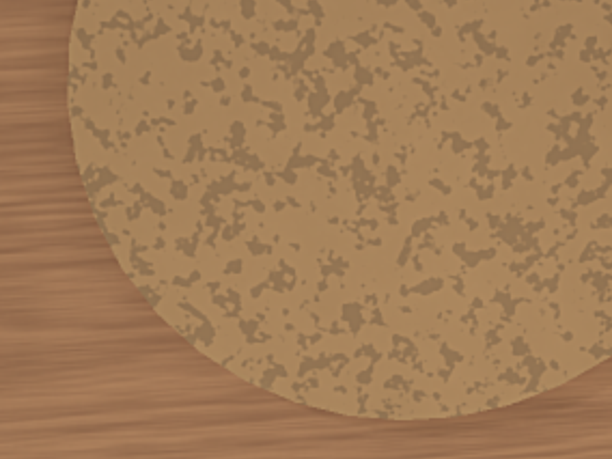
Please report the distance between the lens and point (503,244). 16.4 cm.
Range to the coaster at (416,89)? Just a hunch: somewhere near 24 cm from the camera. 15.6 cm.
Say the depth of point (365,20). 15.3 cm.
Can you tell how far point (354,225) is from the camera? 16.2 cm.
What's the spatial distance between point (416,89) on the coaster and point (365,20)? 1.2 cm.
